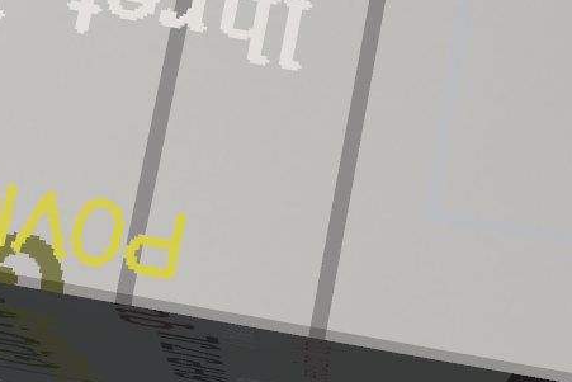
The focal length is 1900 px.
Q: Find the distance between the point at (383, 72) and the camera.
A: Around 17cm
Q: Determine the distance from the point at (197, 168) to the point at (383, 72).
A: Around 1.9cm
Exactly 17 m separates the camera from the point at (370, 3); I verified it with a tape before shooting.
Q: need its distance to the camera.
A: About 17.1cm, going by the photo. Is 17 m a typo?
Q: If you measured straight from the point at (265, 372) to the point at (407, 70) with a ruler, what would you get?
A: Around 3.8cm
